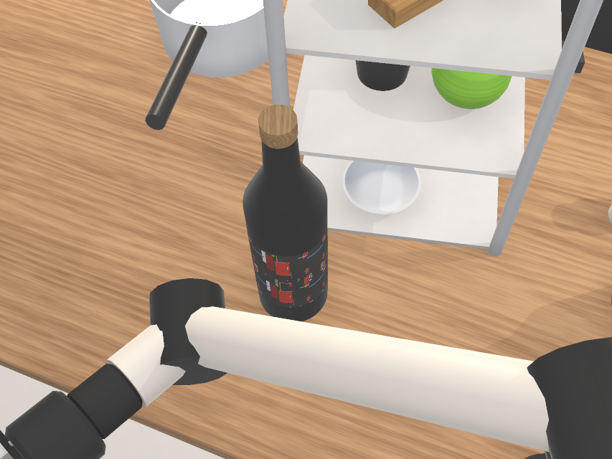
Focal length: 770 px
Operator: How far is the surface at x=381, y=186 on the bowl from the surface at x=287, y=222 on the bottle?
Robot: About 26.8 cm
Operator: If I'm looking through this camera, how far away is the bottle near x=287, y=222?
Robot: About 66.3 cm
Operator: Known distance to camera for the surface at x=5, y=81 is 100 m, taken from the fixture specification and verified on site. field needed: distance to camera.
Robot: About 101.6 cm, going by the photo. Is 100 m a typo?
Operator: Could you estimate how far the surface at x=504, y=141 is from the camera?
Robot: About 76.3 cm
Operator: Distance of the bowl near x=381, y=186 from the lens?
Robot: About 90.6 cm
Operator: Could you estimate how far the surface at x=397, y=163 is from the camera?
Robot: About 75.6 cm
